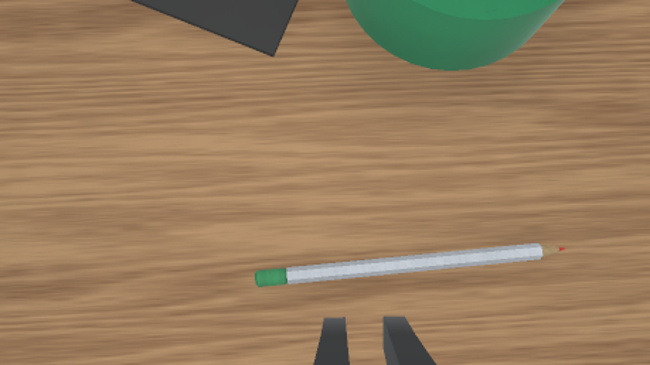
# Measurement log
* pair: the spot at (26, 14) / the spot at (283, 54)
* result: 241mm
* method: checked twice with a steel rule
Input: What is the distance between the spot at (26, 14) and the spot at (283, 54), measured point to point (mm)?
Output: The straight-line distance between the spot at (26, 14) and the spot at (283, 54) is 241mm.
